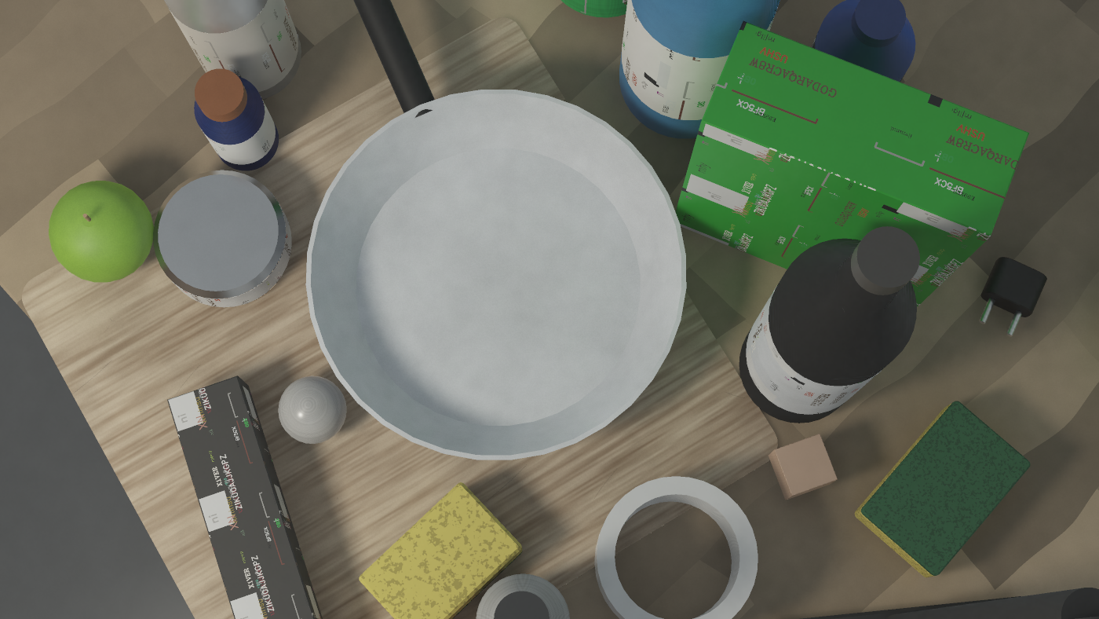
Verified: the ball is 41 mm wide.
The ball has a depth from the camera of 1048 mm.
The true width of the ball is 41 mm.
